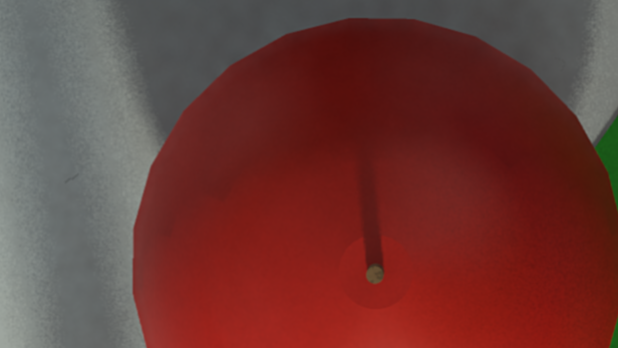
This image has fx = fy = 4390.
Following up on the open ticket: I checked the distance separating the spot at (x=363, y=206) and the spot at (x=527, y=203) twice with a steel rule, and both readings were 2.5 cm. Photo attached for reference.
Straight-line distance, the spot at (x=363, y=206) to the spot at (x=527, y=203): 2.5 cm.
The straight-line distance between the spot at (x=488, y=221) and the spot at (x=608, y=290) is 2.8 cm.
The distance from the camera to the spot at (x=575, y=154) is 66.4 cm.
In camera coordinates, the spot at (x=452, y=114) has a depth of 65.2 cm.
